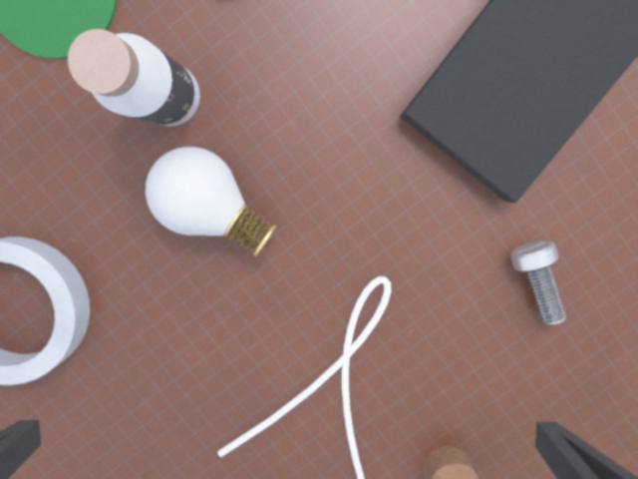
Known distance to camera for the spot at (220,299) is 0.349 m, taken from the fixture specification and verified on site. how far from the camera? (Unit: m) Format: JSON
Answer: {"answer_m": 0.349}
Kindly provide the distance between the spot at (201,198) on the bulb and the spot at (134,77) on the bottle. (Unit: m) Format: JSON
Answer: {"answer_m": 0.077}
